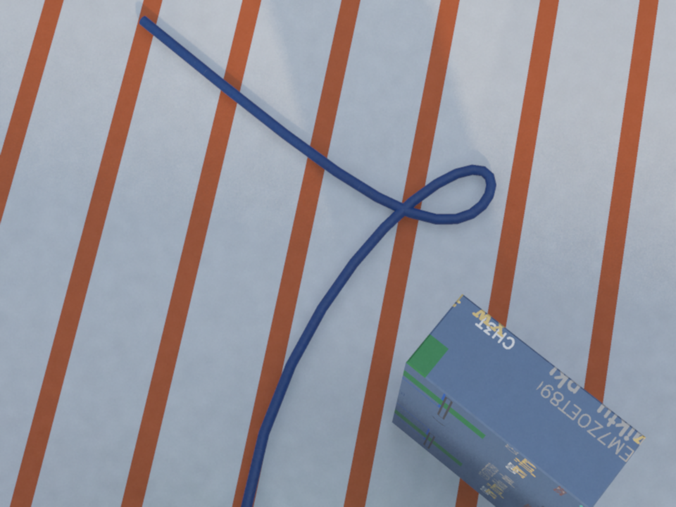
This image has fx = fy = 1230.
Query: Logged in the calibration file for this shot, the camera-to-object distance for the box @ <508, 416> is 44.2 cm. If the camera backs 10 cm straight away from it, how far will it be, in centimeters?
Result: 54.2 cm
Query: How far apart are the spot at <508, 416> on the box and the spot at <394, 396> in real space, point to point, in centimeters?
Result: 16.3 cm
